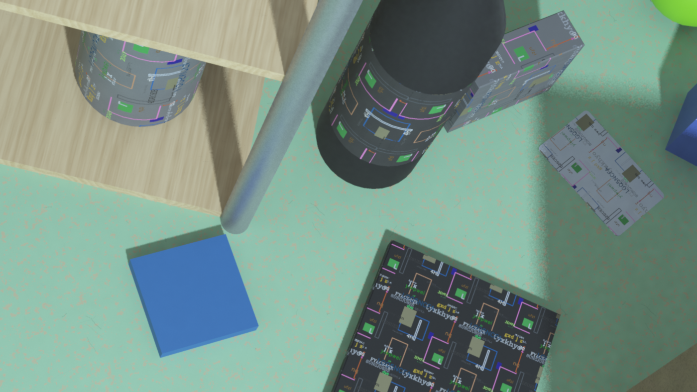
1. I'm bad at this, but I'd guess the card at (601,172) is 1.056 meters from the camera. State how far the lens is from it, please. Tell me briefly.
1.163 meters from the camera.
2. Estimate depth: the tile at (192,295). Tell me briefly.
Looks like 1.042 meters.
